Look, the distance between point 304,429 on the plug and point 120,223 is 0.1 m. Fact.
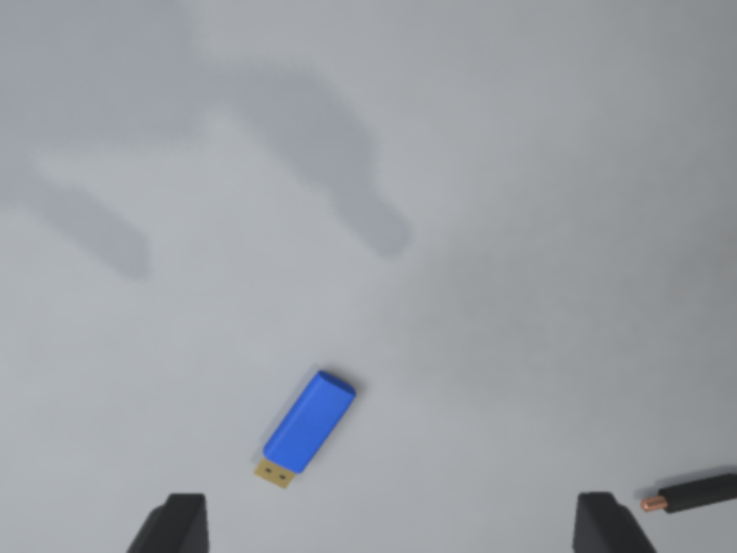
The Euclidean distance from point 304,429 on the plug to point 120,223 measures 0.1 m.
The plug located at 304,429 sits 0.22 m from the camera.
